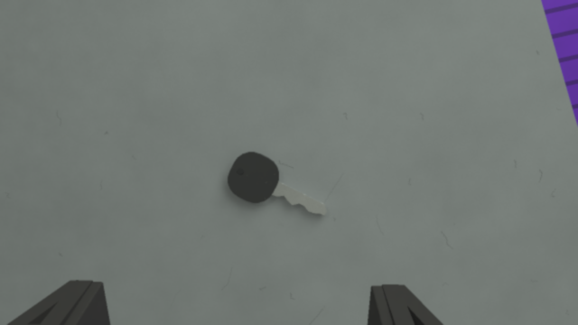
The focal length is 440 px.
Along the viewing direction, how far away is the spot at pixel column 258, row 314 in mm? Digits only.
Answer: 266
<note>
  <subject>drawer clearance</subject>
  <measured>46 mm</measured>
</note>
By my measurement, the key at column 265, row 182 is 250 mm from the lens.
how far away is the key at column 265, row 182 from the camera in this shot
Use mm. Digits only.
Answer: 250
